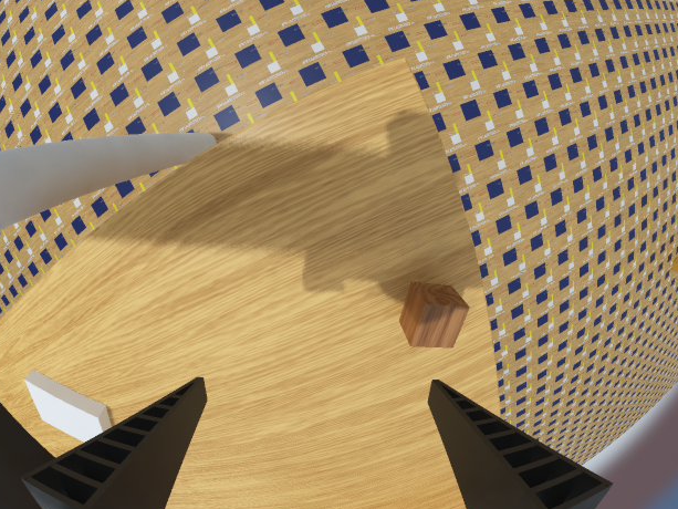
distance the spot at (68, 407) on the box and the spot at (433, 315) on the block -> It's about 427 mm.
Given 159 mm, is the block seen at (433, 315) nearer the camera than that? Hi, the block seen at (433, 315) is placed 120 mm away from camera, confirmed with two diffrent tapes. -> Yes
